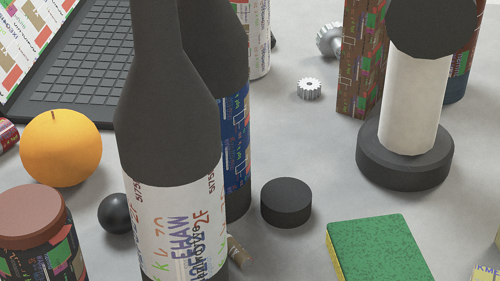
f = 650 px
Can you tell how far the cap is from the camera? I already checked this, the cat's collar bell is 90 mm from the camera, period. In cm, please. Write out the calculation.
Actual span ≈ 4.9 cm
Edge pixels: (260, 202), (311, 202)
Apparent span = 311 - 260 = 51 px
Depth = focal length * actual span / apparent span = 650 * 4.9 / 51 = 62.5 cm
